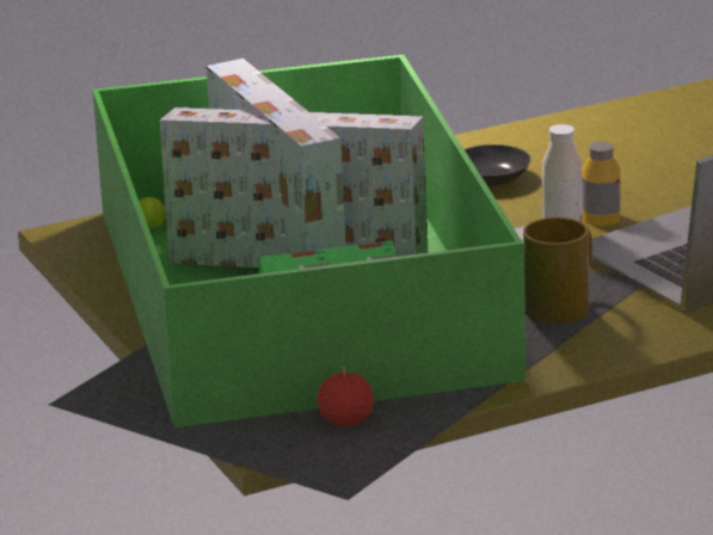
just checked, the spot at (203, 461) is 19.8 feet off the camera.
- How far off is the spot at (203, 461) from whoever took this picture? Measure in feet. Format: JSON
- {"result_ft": 19.8}
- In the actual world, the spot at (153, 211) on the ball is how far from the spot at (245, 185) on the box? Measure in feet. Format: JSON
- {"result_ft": 0.8}
